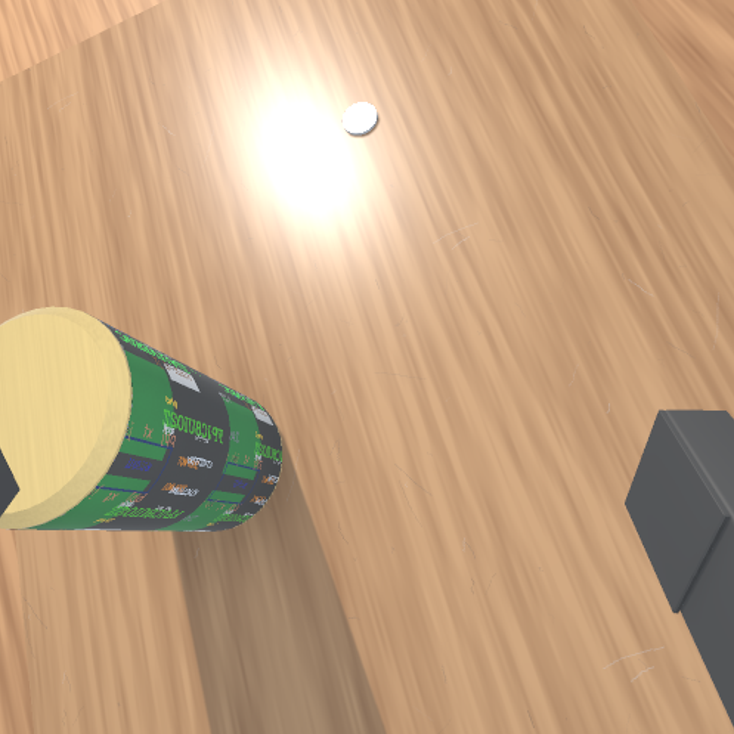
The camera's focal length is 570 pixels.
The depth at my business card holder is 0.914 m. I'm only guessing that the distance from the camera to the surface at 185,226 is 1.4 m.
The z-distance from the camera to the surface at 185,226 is 0.323 m.
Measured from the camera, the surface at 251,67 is 0.344 m away.
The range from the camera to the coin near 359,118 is 0.312 m.
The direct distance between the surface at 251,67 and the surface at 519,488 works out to 0.284 m.
